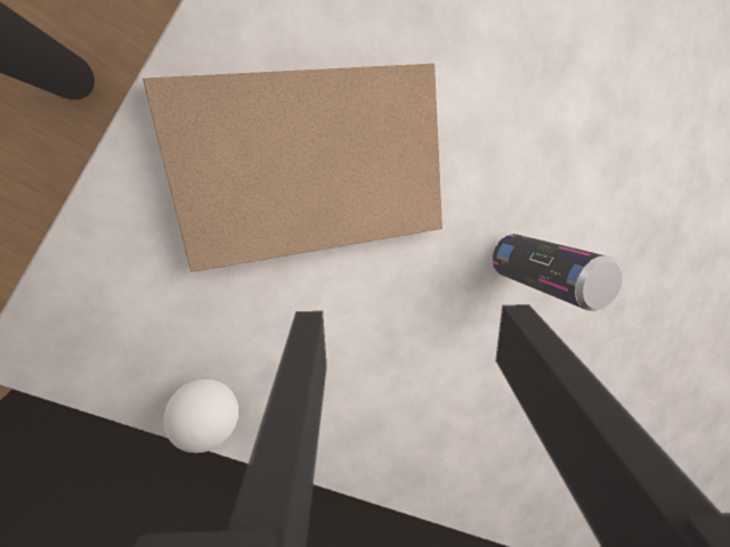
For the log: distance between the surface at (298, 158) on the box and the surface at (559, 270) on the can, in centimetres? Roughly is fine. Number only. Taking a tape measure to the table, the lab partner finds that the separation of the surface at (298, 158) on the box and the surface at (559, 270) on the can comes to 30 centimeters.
30

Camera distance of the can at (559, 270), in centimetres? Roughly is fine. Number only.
42

